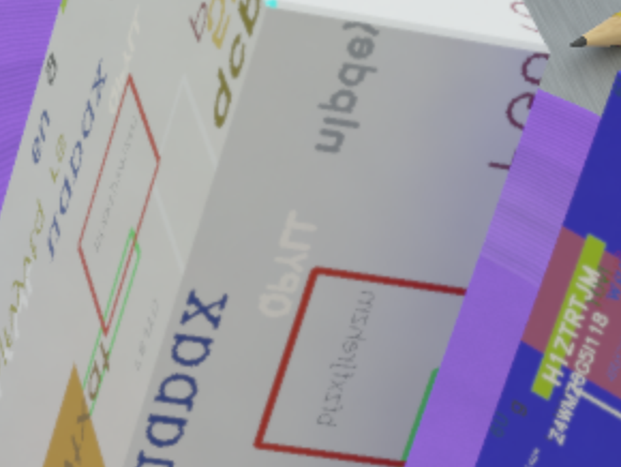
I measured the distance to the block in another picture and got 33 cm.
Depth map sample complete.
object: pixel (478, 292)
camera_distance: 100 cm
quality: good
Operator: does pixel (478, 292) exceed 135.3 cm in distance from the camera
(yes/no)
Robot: no
